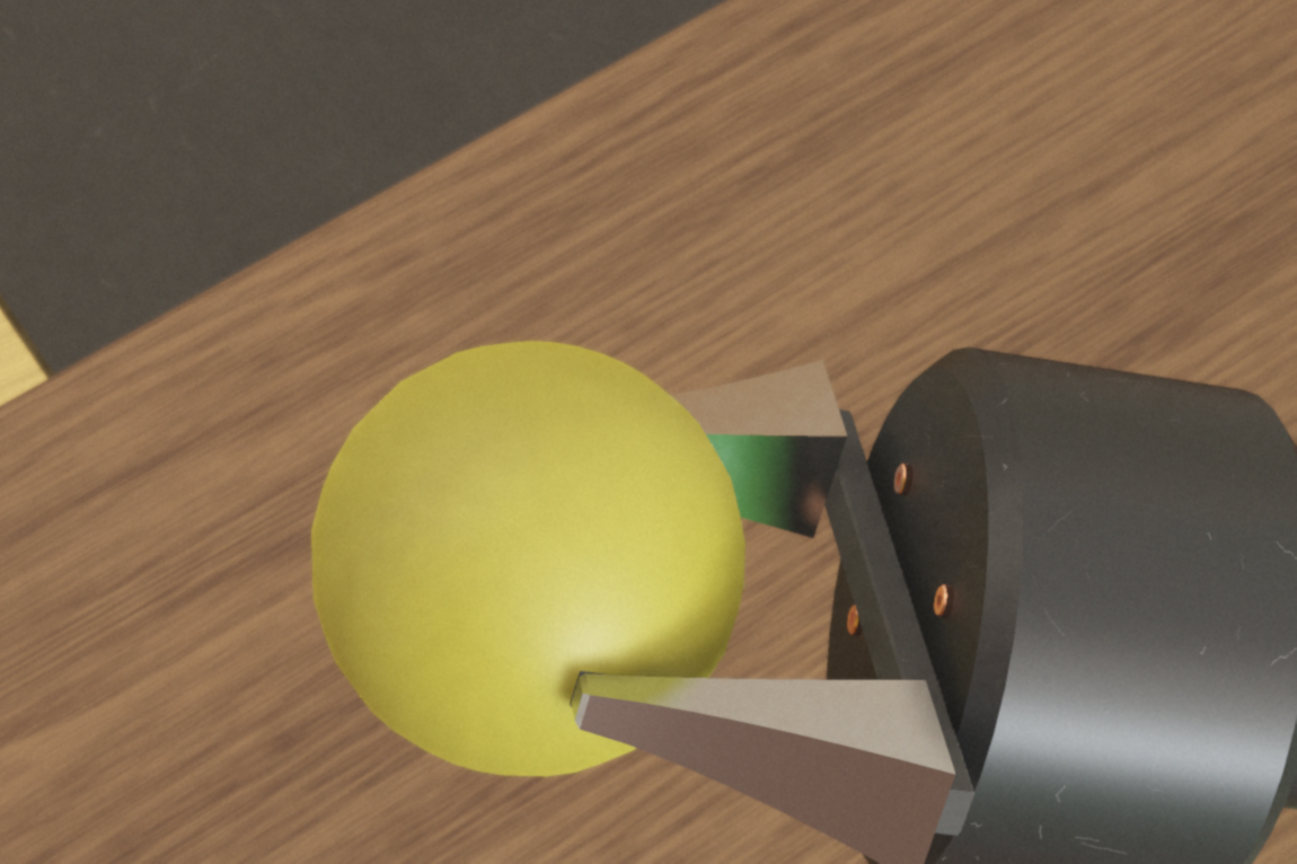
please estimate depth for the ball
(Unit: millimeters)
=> About 682mm.
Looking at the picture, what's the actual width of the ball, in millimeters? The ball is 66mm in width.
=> 66mm.
